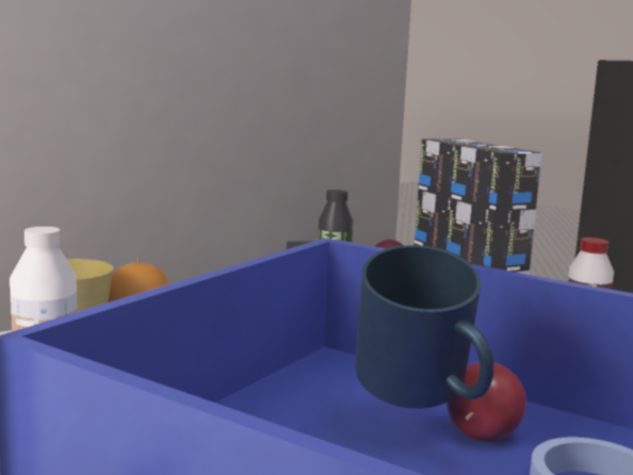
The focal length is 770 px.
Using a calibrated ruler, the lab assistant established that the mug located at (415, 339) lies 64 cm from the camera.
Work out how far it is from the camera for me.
64 cm.

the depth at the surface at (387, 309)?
Roughly 63.7 cm.

